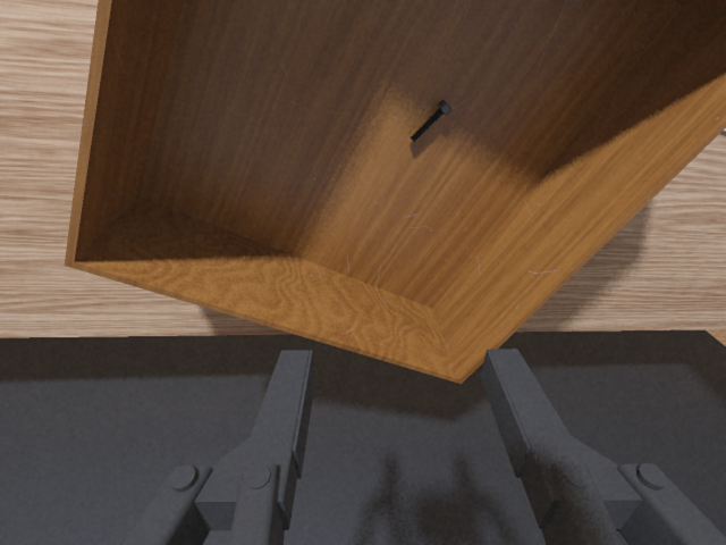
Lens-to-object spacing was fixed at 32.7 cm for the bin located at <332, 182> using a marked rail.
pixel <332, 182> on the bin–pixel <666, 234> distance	38.9 cm
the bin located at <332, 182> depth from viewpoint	32.7 cm
